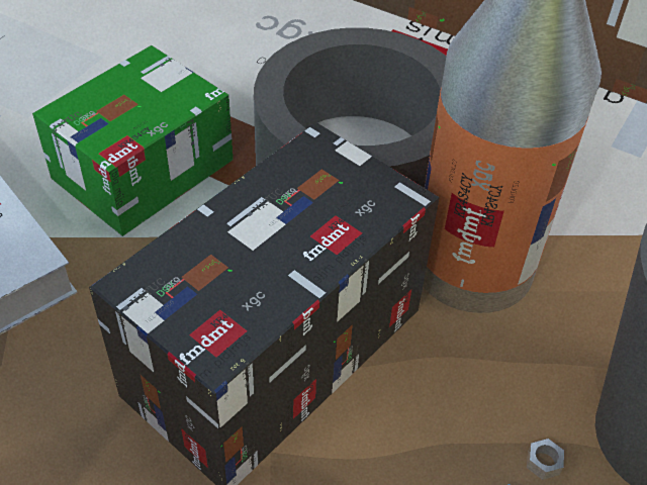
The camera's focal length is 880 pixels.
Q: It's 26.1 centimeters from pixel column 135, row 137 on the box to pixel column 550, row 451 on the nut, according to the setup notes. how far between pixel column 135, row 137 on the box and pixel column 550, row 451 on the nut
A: 26.1 centimeters
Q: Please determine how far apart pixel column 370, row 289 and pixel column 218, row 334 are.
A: 8 centimeters
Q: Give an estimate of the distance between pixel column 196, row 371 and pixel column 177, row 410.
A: 4.6 centimeters
